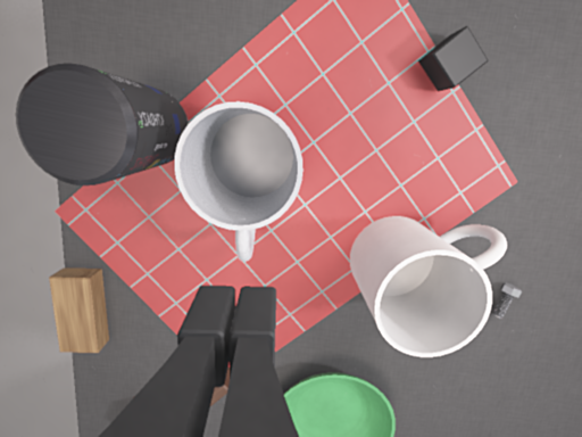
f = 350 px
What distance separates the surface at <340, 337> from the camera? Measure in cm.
~36.8 cm
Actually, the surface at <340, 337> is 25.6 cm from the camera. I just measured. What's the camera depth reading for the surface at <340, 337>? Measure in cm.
25.6 cm
